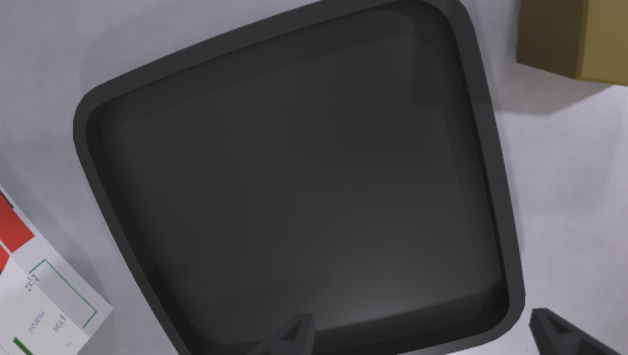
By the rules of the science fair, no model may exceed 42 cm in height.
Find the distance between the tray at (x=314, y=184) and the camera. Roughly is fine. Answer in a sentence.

The tray at (x=314, y=184) sits about 16 cm away.

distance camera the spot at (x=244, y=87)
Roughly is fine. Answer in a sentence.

The depth is 16 cm.

